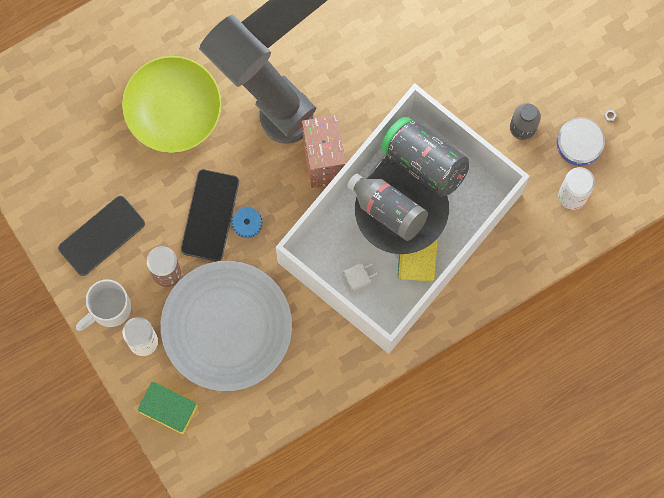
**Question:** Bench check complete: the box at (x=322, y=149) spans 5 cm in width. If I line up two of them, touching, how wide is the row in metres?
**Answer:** 0.1

